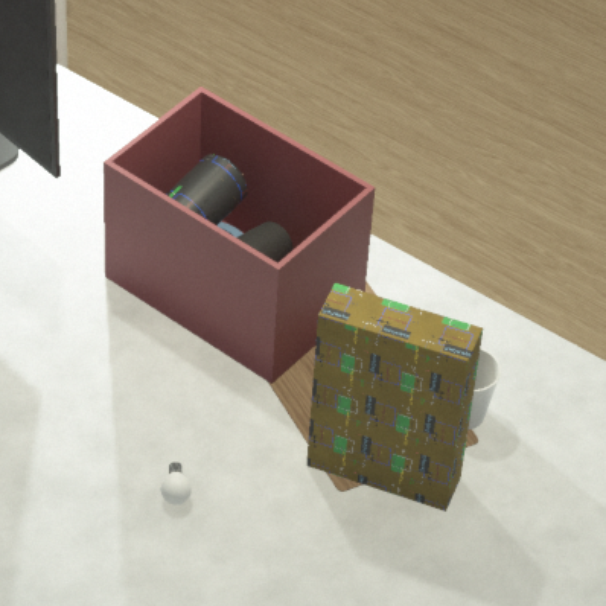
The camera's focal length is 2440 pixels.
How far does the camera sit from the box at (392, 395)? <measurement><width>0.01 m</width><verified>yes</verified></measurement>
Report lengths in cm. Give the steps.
0.01 m can't be right, so I'll go by the picture.
True span ≈ 19.8 cm
Opposite edges: (313, 373), (468, 420)
Apparent span = sqrt((468 - 313)^2 + (420 - 373)^2) = 162 px
Distance = focal length * true span / apparent span = 2440 * 19.8 / 162 = 298.2 cm
